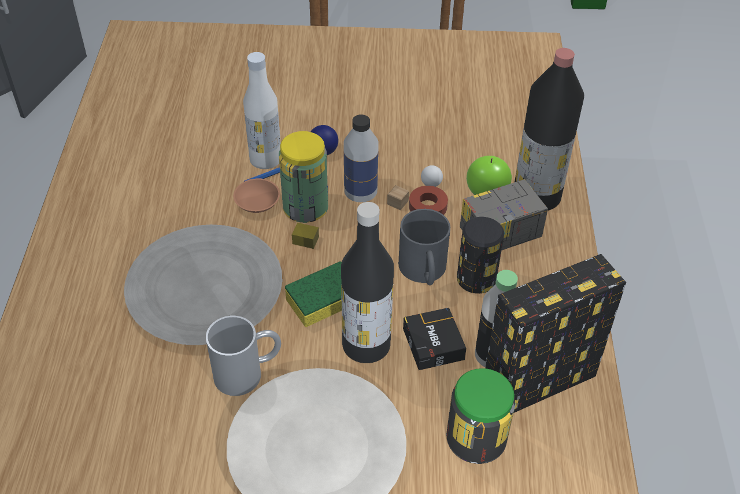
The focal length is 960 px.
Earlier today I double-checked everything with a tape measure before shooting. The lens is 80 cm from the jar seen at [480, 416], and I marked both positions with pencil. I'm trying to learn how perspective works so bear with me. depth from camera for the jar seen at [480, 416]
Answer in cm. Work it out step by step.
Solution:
Distance from the camera = 80.0 cm (given)
There's nothing to calculate: the depth is 80.0 cm.
